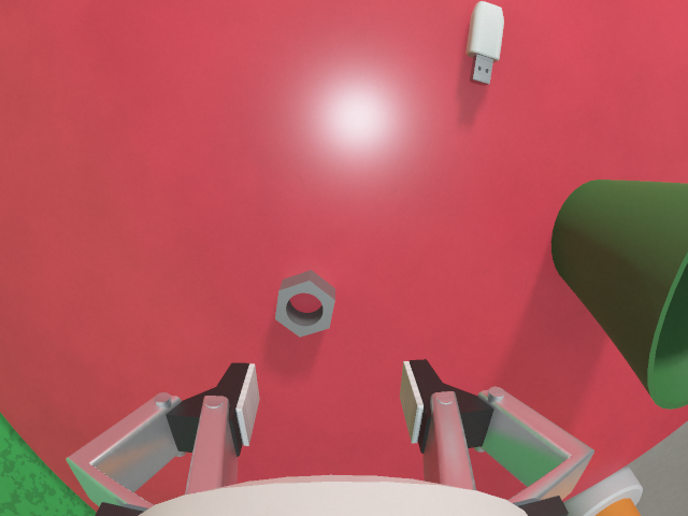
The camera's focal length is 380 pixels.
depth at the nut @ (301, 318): 0.178m
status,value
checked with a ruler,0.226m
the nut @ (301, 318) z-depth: 0.226m
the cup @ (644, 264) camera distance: 0.124m
